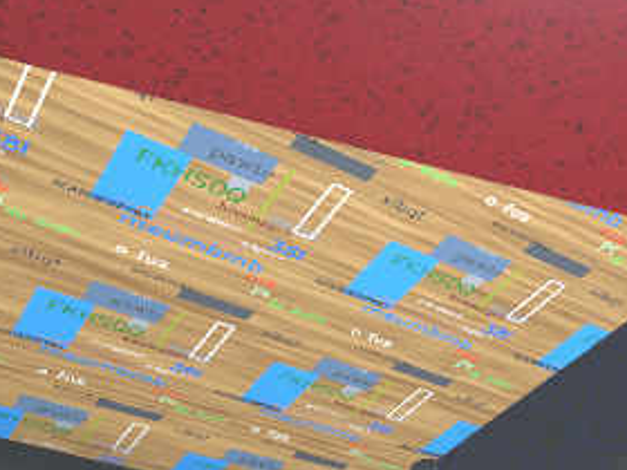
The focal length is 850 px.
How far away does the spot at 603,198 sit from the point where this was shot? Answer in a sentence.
Its depth is about 18.6 inches.
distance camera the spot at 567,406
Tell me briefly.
About 95.9 inches from the camera.
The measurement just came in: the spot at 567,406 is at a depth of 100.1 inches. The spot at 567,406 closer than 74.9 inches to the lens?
no
